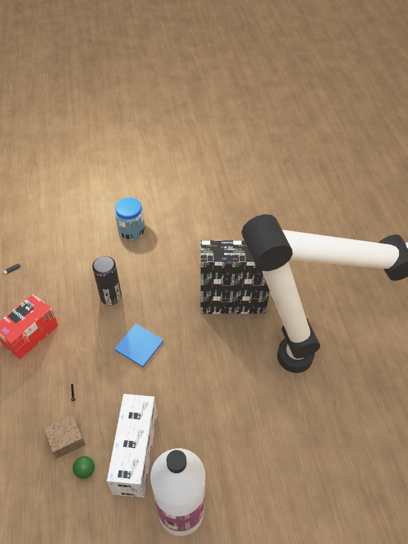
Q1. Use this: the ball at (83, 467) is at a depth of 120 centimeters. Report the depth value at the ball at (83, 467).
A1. 120 centimeters

